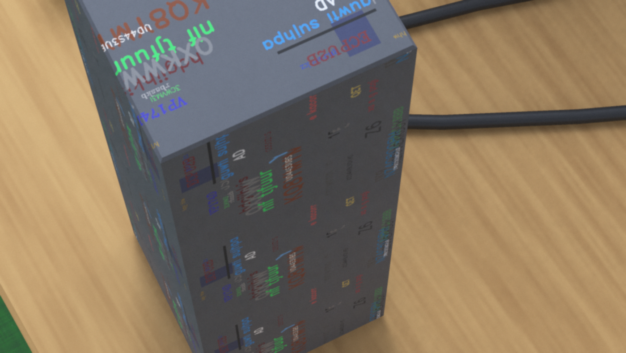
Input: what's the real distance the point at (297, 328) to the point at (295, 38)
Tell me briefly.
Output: My estimate is 167 millimetres.
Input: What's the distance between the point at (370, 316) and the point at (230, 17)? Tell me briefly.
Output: Straight line: 195 millimetres.
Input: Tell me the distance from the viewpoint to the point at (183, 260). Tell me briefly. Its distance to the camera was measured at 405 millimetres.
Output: 405 millimetres, as you mentioned.
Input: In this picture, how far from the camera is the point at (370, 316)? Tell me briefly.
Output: The camera is 533 millimetres from the point at (370, 316).
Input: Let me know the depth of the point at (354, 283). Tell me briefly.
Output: The camera is 493 millimetres from the point at (354, 283).
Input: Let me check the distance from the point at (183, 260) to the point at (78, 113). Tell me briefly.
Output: 182 millimetres
